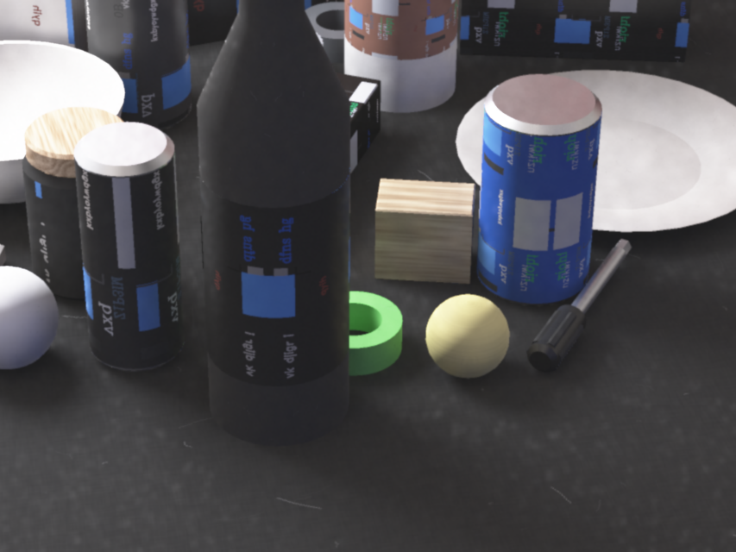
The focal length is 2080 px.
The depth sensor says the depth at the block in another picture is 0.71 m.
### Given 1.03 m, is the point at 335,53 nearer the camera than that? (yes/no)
no

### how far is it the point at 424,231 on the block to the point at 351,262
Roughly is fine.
0.06 m

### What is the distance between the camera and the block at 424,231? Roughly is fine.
1.21 m

